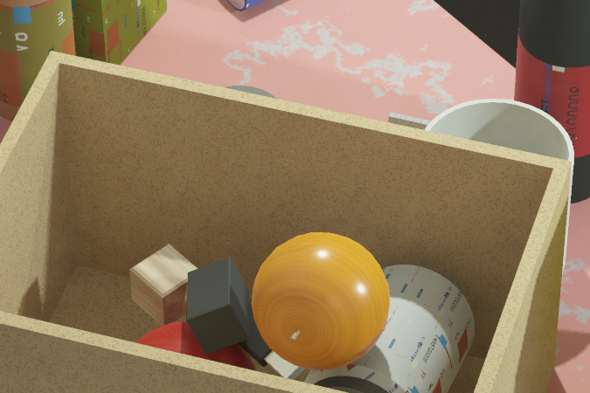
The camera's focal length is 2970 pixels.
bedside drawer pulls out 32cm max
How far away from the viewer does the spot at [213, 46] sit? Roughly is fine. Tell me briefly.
Somewhere near 192cm.
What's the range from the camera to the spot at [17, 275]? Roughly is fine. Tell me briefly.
Approximately 167cm.
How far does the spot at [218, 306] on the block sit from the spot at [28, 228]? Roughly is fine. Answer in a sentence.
The distance is about 13cm.
